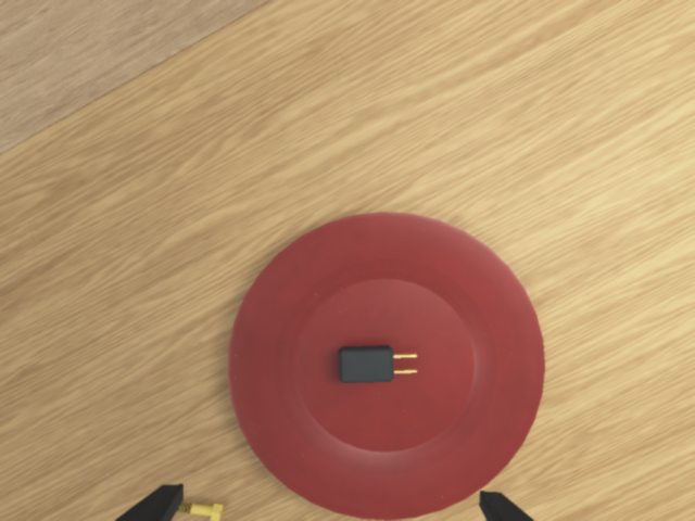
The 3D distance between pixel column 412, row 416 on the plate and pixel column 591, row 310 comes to 170 mm.
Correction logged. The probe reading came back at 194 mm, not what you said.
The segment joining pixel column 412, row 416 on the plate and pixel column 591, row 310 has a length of 194 mm.
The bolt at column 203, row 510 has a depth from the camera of 436 mm.
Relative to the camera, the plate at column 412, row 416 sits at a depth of 433 mm.
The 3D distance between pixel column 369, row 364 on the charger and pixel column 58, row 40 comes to 1360 mm.
